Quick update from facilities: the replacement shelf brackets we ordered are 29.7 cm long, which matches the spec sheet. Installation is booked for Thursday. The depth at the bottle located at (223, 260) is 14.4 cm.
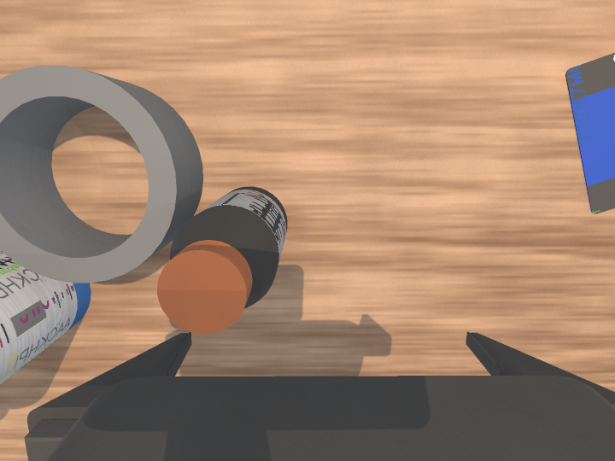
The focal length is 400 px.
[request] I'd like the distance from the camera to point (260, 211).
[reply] 19.9 cm
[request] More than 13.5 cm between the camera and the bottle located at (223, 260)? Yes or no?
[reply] yes
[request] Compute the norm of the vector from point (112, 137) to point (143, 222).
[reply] 7.9 cm
